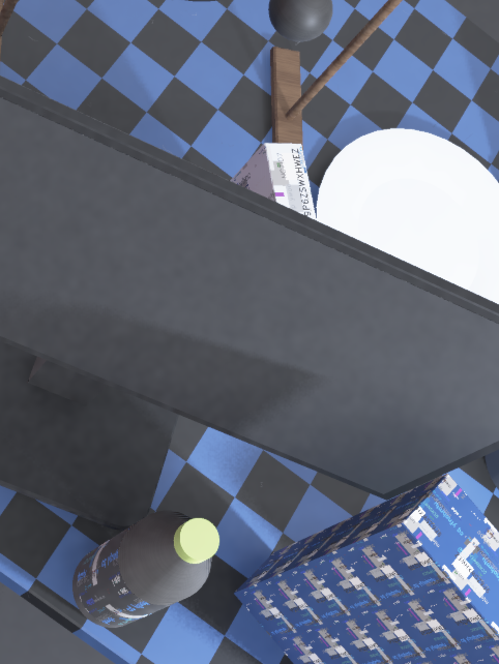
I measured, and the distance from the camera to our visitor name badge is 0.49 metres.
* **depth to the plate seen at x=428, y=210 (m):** 1.43
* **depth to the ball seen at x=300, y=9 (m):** 1.18
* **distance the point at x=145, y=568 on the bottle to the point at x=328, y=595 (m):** 0.16
